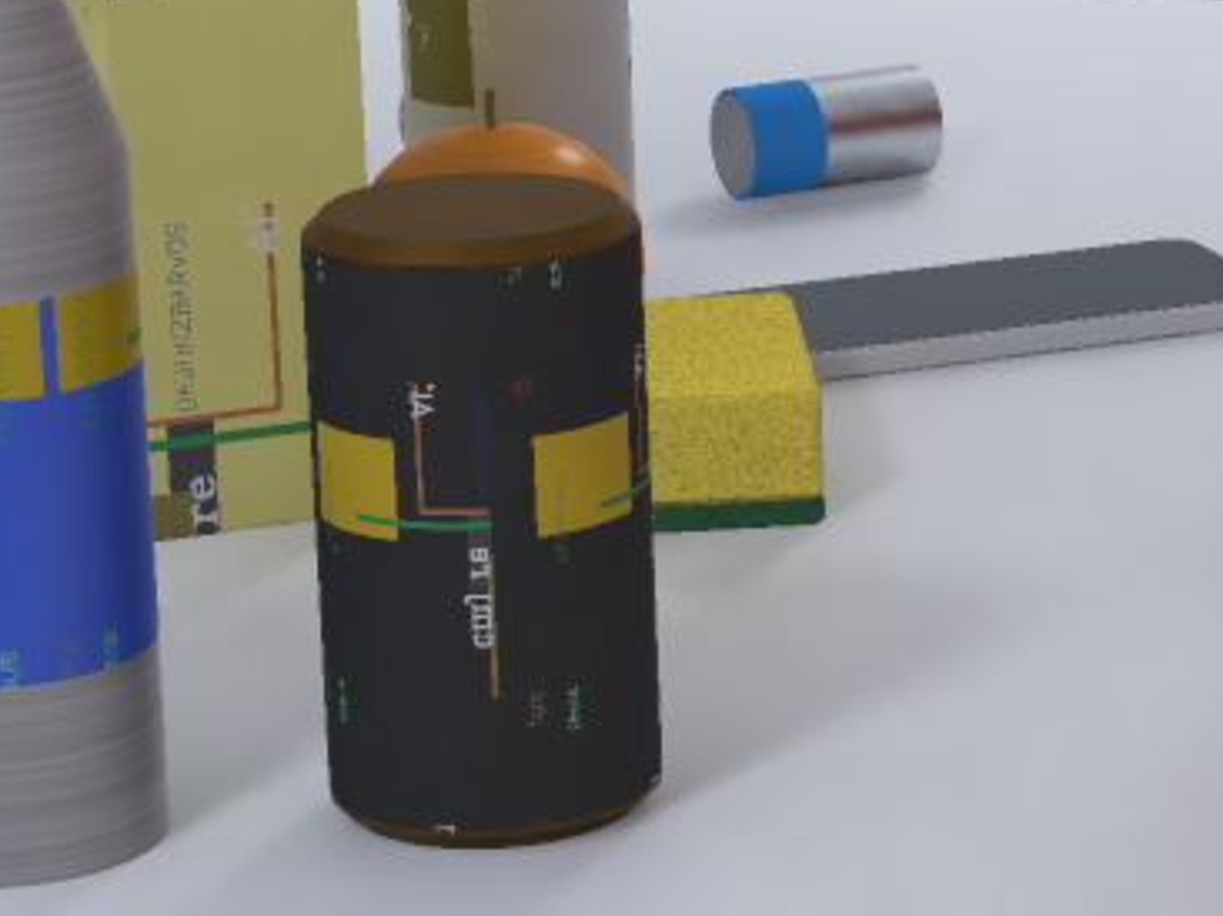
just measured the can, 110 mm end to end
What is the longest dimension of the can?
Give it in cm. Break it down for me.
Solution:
True size = 11.0 cm (given)
There's nothing to calculate: the length is 11.0 cm.
